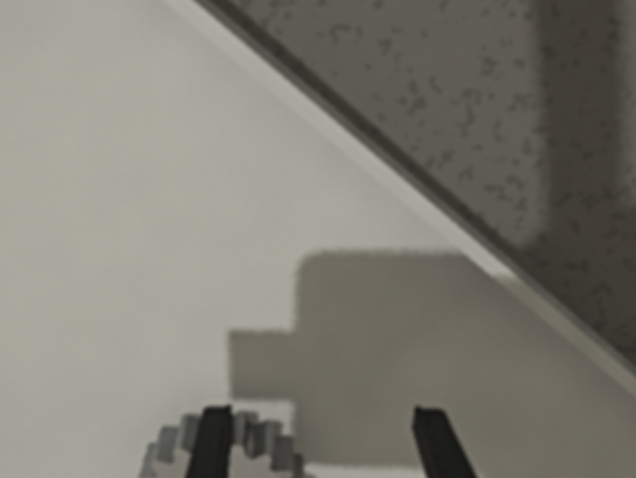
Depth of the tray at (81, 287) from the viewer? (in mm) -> around 134 mm
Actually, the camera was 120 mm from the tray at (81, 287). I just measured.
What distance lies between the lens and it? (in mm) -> 120 mm
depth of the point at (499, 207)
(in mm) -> around 120 mm
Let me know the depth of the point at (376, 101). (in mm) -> around 110 mm
